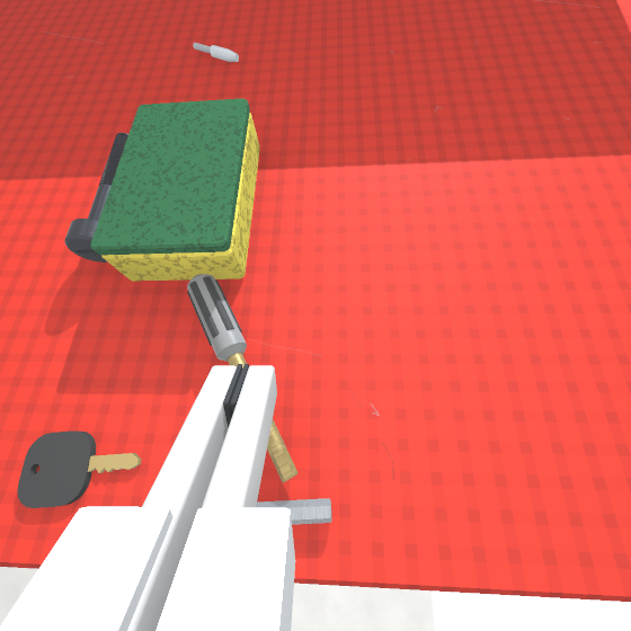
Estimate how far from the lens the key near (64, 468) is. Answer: About 12.9 cm.
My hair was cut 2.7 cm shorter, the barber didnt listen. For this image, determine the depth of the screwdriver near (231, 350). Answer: About 13.4 cm.
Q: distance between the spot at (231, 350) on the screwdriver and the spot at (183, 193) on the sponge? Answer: About 7.6 cm.
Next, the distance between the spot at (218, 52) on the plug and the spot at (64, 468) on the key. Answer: About 27.2 cm.
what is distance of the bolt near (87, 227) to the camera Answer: About 15.3 cm.
